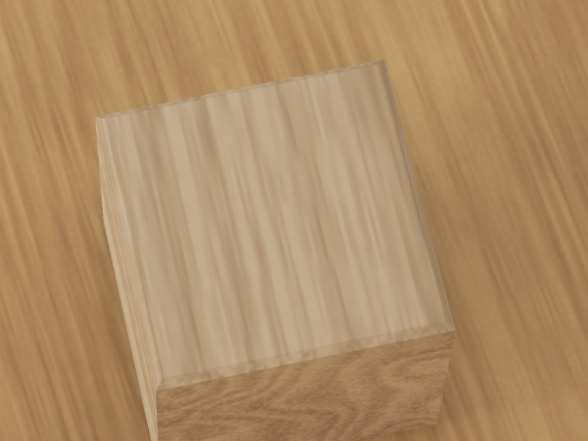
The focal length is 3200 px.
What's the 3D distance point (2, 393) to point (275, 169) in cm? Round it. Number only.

6

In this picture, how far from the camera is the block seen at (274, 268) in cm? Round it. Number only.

43

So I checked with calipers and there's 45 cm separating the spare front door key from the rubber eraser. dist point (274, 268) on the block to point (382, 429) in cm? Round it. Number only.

4

